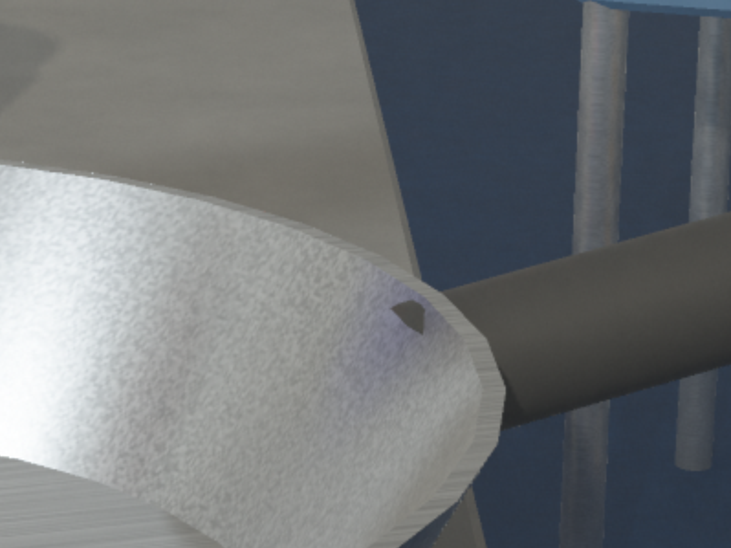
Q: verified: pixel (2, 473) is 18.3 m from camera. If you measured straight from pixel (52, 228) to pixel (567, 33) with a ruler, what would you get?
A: 132.1 in
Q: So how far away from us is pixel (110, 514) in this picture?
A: 17.7 in
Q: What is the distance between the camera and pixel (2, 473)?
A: It looks closer to 18.3 in, so I'd double-check that 18.3 m.
